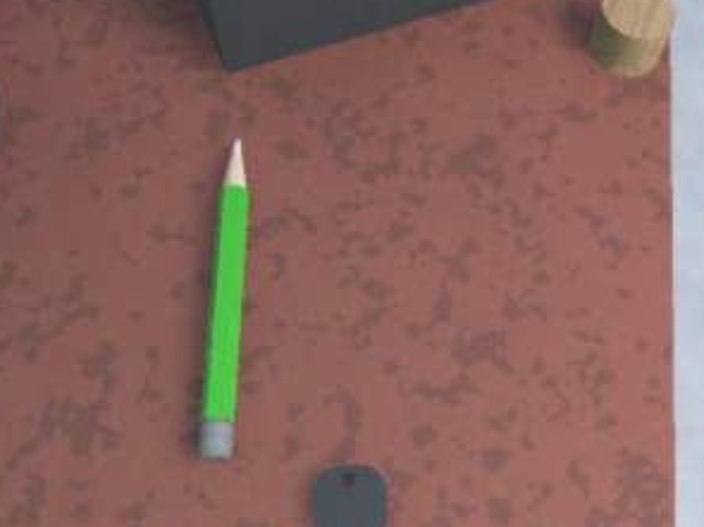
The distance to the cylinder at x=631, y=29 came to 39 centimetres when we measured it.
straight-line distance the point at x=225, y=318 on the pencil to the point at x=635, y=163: 20 centimetres
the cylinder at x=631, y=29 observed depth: 39 centimetres
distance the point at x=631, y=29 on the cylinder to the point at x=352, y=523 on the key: 26 centimetres
